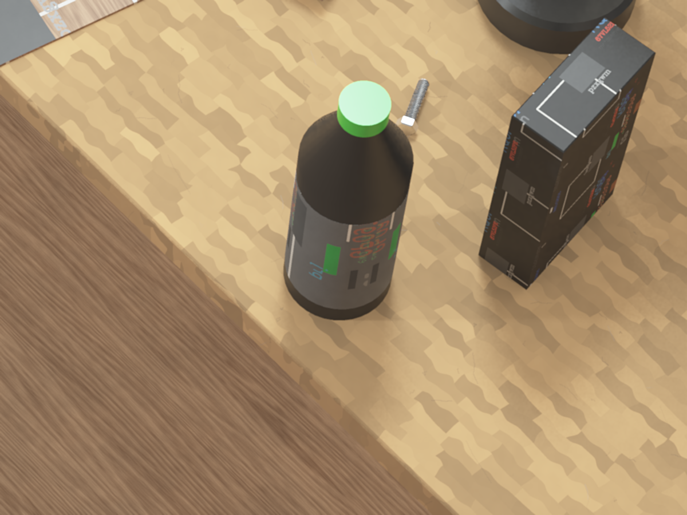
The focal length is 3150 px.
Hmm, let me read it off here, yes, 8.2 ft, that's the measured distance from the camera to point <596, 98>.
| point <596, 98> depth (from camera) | 8.2 ft |
